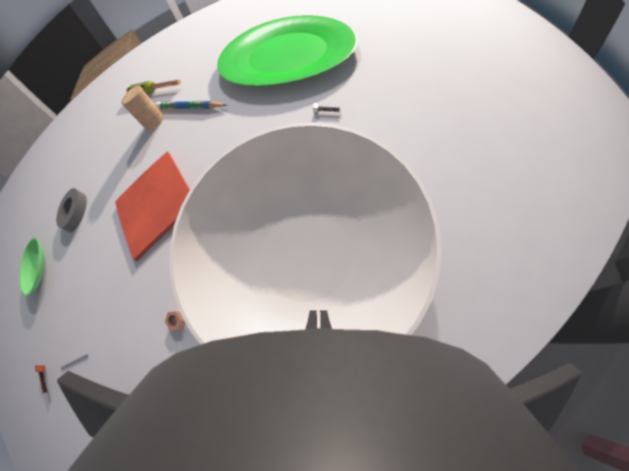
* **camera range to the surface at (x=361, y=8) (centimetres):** 32.9
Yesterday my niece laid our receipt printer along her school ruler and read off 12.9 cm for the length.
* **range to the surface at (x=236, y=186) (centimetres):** 20.2
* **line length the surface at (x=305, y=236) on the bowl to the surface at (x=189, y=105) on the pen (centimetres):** 23.3
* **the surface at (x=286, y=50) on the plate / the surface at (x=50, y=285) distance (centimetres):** 47.9
